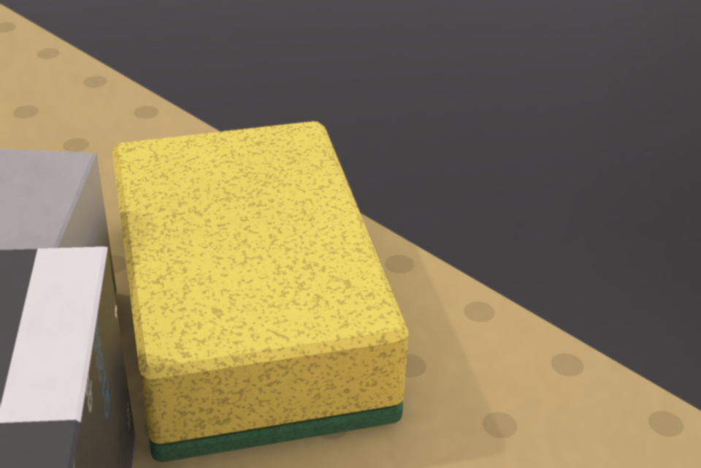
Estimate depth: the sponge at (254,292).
282 millimeters.
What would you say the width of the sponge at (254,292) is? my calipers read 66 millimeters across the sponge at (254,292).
66 millimeters.
